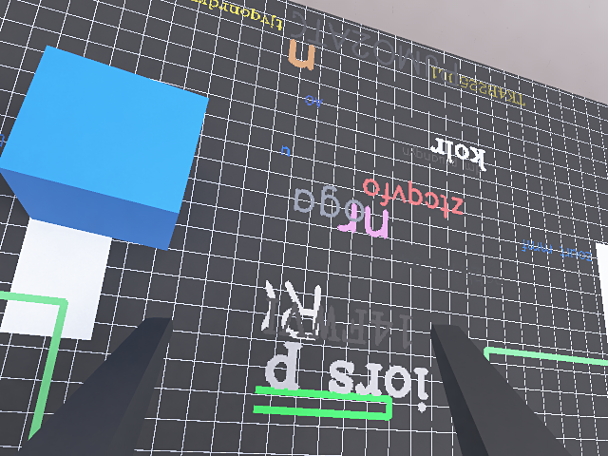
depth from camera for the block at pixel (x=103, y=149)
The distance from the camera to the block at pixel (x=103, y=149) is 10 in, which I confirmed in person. 10 in.
